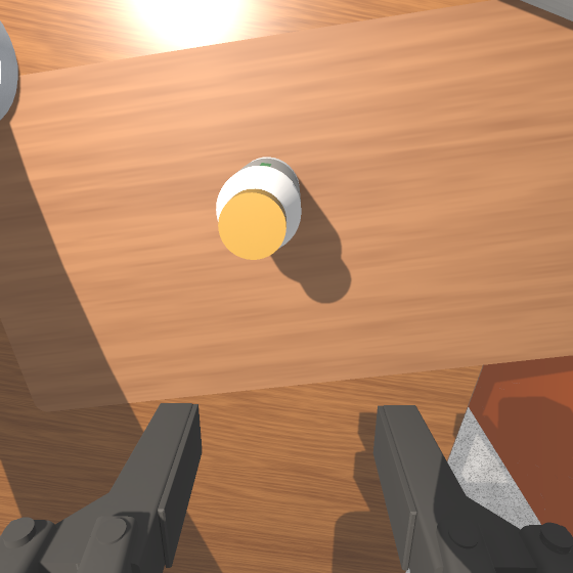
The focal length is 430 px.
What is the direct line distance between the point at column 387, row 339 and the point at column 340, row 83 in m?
0.19

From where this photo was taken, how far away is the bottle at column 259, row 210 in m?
0.19

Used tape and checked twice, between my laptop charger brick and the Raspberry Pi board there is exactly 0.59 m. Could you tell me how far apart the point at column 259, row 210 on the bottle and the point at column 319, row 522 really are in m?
0.34

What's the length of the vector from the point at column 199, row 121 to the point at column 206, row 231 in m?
0.07

